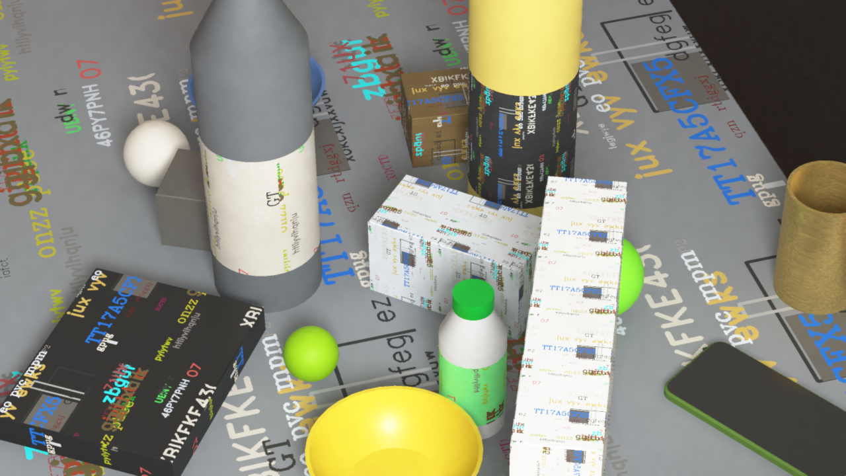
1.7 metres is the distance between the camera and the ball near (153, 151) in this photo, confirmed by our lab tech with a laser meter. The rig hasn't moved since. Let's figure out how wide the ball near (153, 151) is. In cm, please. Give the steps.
Distance = 170.0 cm (given)
Opposite edges: (131, 175), (173, 125)
Span in pixels = sqrt((173 - 131)^2 + (175 - 125)^2) = 65 px
Focal length ≈ 2020 px
True span = distance * span in pixels / focal length = 170.0 * 65 / 2020 = 5.5 cm
